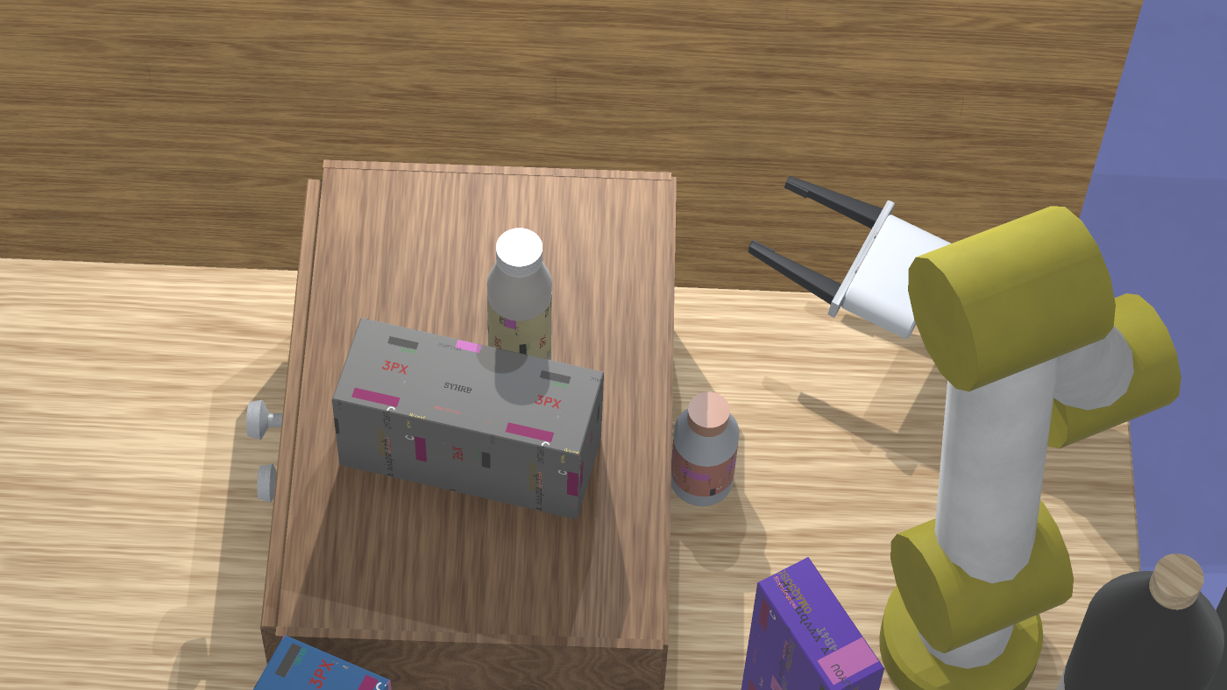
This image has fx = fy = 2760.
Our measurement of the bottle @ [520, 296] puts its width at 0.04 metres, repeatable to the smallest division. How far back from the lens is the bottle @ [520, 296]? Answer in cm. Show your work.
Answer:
Physical span ≈ 4.0 cm (from the question)
Edge pixels: (487, 293), (551, 293)
Span in the image = 551 - 487 = 64 px
Depth = focal length * physical span / span in the image = 2760 * 4.0 / 64 = 172.5 cm
